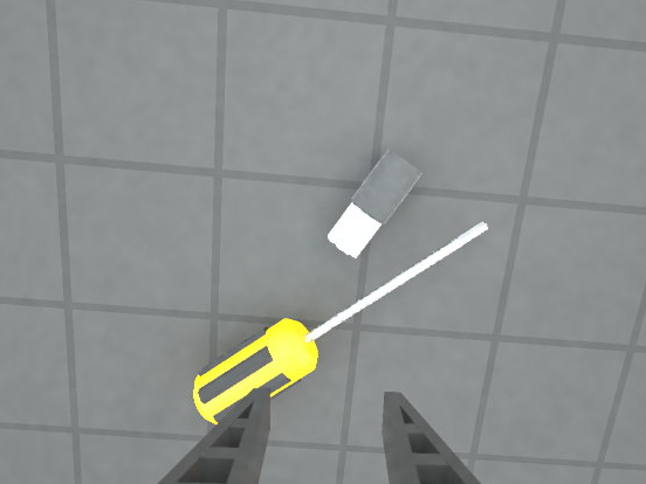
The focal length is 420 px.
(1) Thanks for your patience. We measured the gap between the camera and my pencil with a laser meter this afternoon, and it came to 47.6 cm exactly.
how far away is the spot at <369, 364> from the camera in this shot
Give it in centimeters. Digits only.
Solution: 16.5
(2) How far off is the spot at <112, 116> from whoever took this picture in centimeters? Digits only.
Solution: 14.2
